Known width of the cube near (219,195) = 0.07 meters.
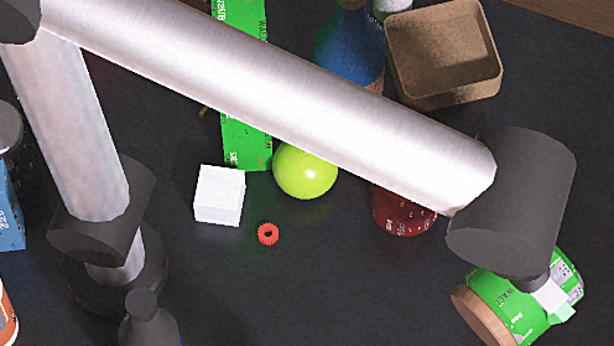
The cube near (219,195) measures 0.07 meters across.
